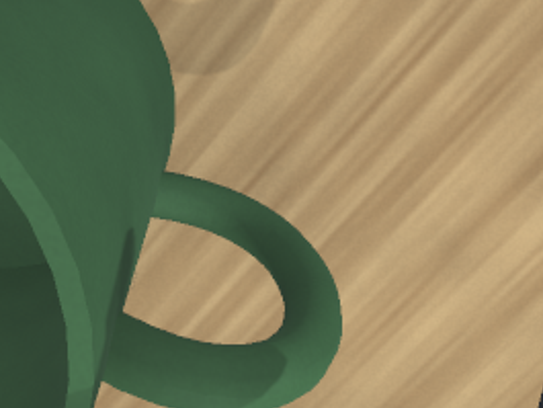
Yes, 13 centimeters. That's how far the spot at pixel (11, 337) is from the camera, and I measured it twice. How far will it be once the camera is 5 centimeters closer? 8 centimeters
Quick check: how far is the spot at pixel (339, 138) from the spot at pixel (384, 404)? around 5.5 centimeters
